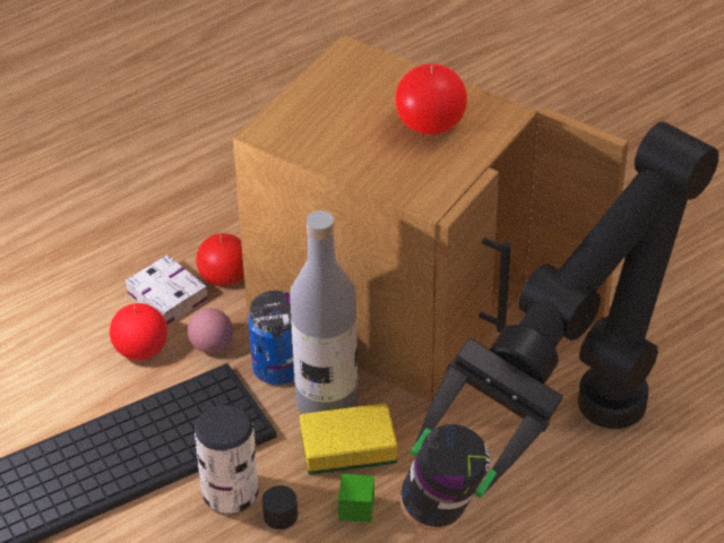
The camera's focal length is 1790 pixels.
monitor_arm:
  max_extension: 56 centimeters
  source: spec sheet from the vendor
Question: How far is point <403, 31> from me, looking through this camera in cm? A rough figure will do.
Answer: 272 centimeters

